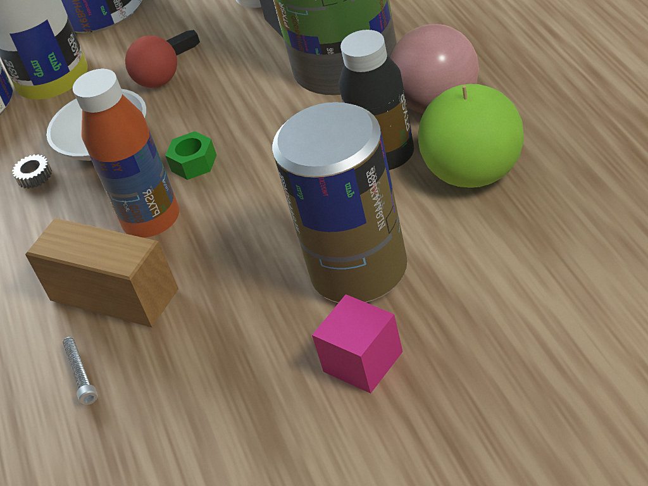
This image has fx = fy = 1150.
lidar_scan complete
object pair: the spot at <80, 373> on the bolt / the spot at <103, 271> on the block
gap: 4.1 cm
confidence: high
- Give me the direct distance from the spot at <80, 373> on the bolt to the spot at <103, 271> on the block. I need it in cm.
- Between the spot at <80, 373> on the bolt and the spot at <103, 271> on the block, the distance is 4.1 cm.
